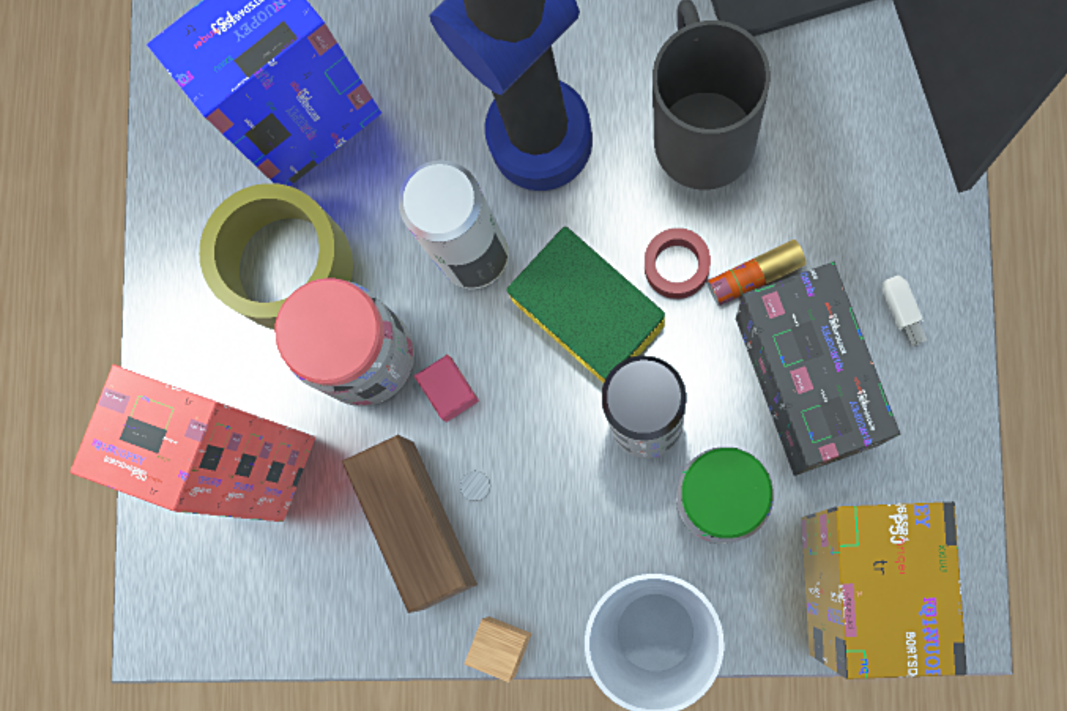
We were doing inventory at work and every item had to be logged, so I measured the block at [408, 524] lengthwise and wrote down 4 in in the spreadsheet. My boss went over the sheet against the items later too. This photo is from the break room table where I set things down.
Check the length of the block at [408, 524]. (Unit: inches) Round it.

4 in

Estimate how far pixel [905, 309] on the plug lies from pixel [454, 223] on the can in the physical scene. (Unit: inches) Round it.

about 11 in

